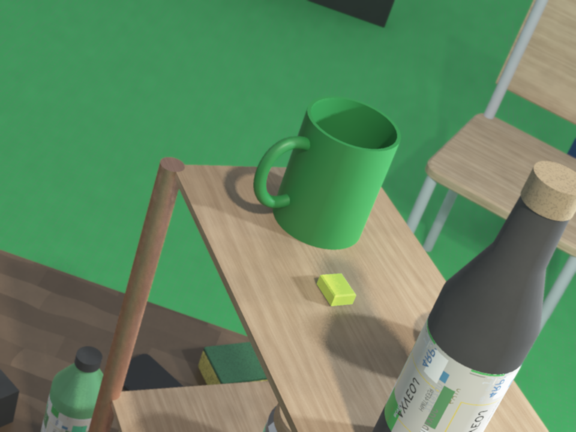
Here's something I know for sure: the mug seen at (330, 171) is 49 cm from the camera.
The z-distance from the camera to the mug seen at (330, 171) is 49 cm.
